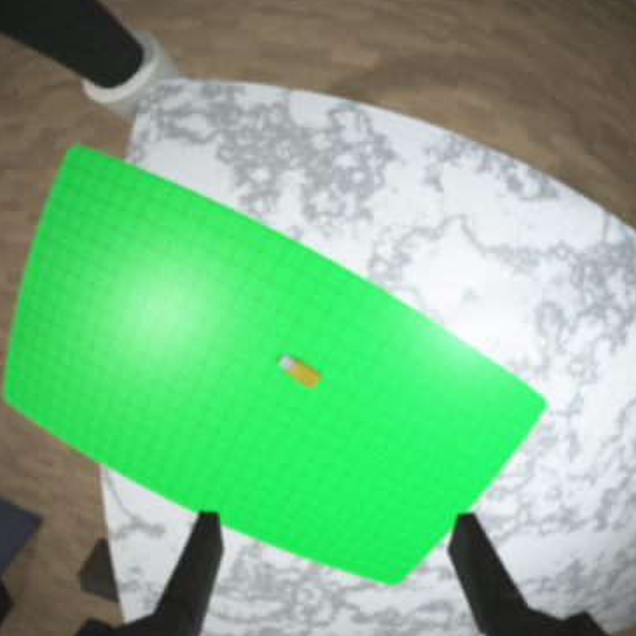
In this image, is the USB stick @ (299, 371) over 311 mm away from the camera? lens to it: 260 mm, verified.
No.

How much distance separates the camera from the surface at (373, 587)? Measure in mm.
311

